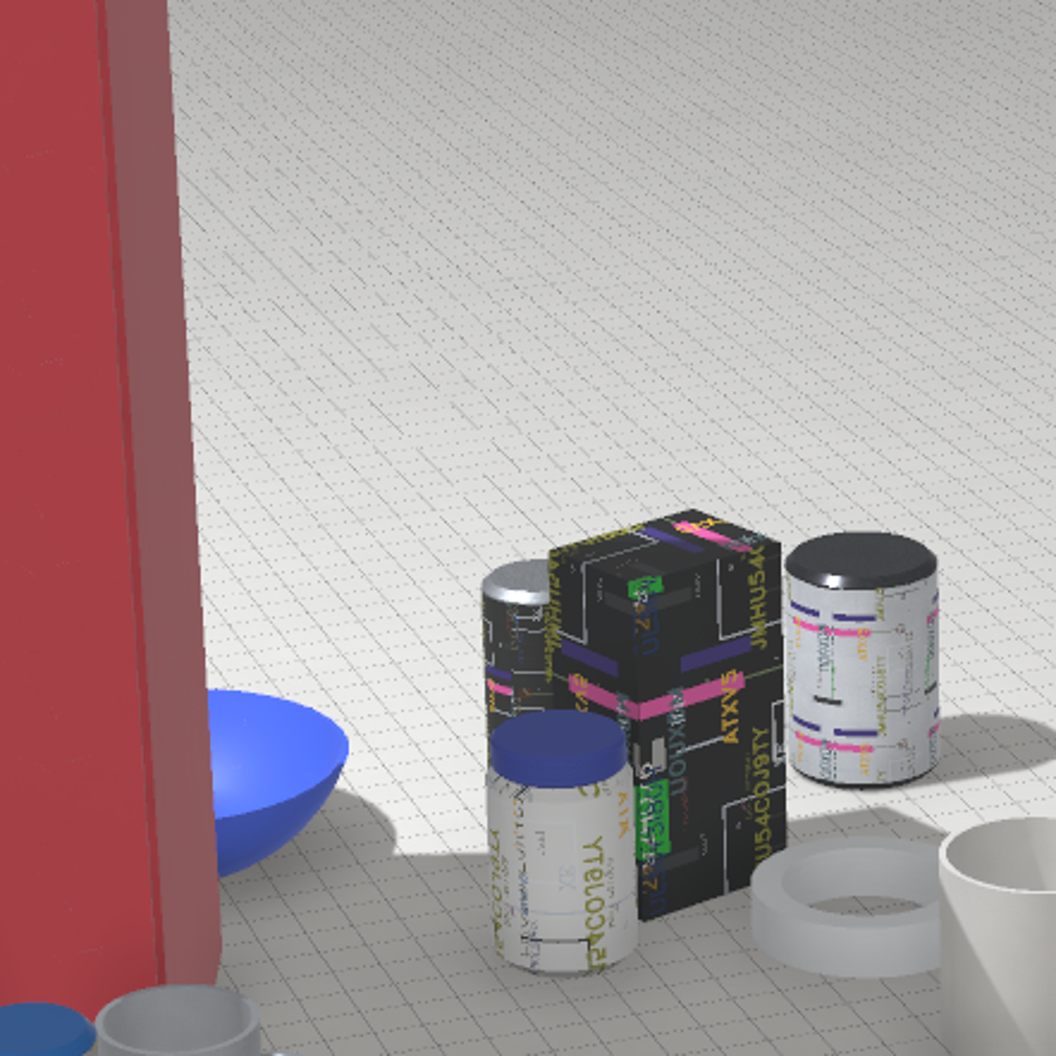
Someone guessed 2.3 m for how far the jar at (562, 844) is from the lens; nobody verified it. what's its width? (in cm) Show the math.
Depth ~ 212.2 cm
Opposite edges: (487, 845), (633, 841)
Size in the image = sqrt((633 - 487)**2 + (845 - 841)**2) = 146 px
Focal length ~ 4770 px
Physical size = depth * size in the image / focal length = 212.2 * 146 / 4770 = 6.5 cm
